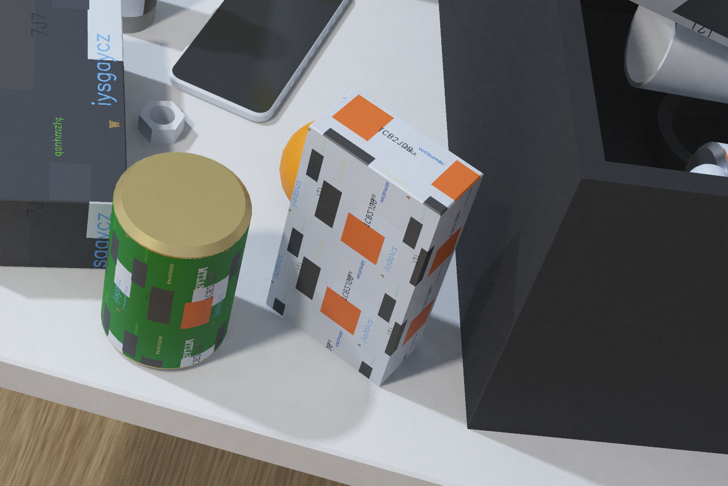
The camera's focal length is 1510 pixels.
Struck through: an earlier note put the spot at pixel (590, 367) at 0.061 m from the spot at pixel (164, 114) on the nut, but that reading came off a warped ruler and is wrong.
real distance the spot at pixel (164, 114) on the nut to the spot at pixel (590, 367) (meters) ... 0.332
